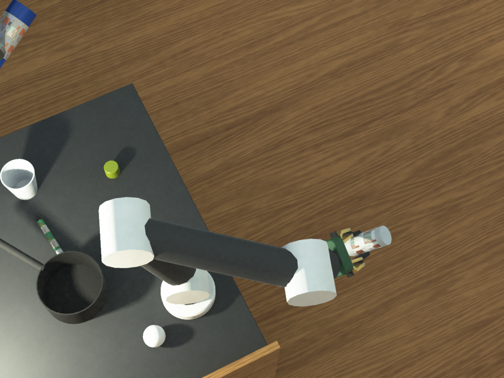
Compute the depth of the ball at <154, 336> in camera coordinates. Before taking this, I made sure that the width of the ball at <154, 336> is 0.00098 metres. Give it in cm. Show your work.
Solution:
0.00098 metres can't be right, so I'll go by the picture.
True span ≈ 5.5 cm
Edges: (143, 336), (165, 336)
Apparent span = 165 - 143 = 22 px
Focal length ≈ 830 px
Distance = focal length × true span / apparent span = 830 × 5.5 / 22 = 207.5 cm
